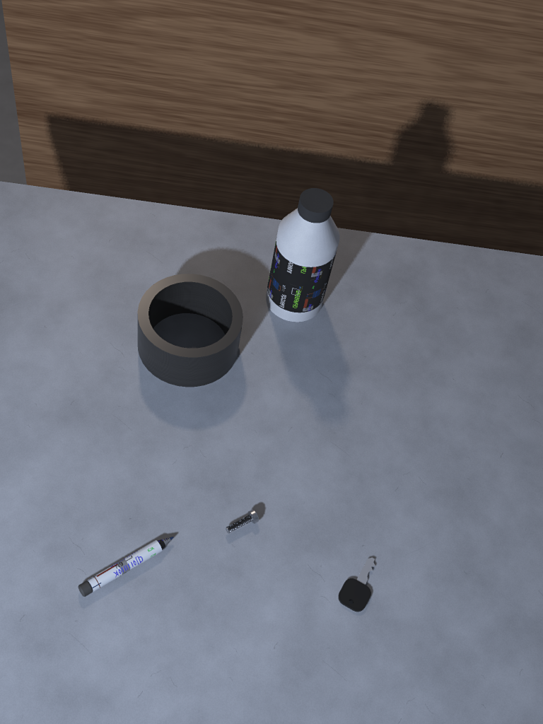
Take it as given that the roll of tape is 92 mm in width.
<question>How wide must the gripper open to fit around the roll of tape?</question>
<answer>92 mm.</answer>
